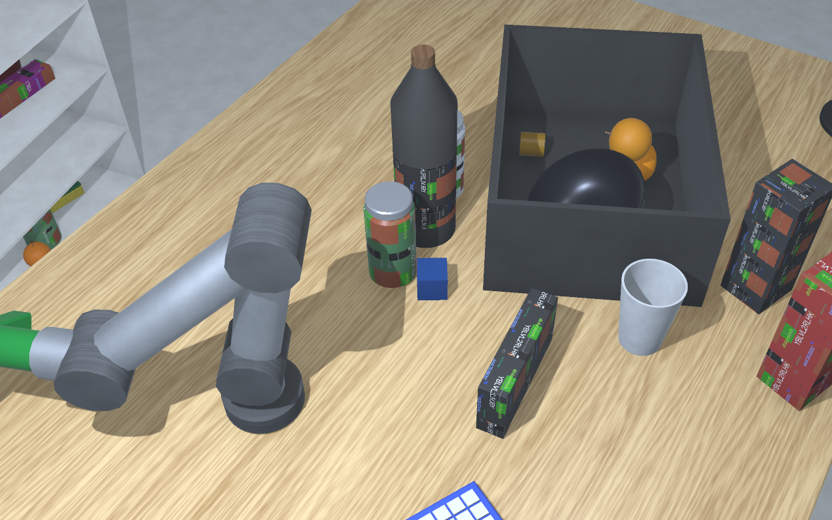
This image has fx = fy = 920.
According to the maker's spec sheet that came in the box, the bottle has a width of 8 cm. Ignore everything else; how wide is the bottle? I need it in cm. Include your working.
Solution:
True size = 8.0 cm, as given
Answer: 8.0 cm
